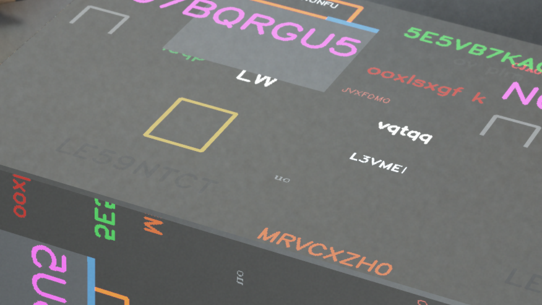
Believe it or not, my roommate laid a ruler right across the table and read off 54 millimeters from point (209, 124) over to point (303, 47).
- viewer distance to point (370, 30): 743 millimeters
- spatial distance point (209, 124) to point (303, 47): 54 millimeters
